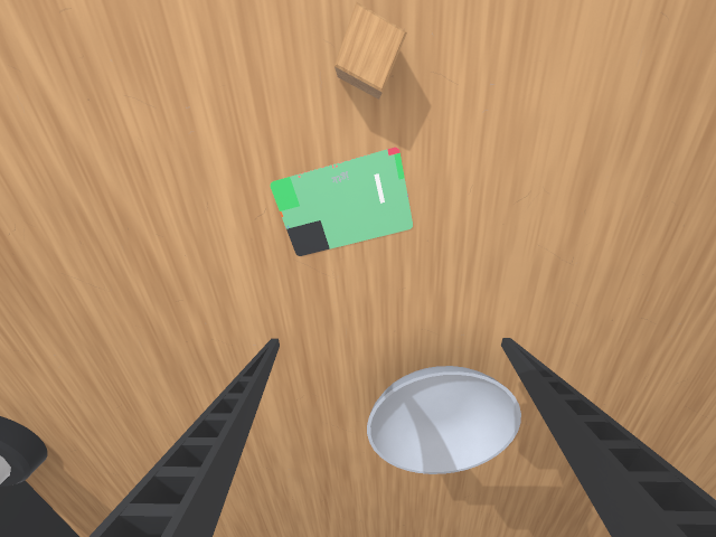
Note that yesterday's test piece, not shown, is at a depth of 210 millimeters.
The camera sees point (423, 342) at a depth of 232 millimeters.
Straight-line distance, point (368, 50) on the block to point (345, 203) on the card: 81 millimeters.
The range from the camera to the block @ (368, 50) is 128 millimeters.
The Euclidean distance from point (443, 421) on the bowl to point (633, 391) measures 178 millimeters.
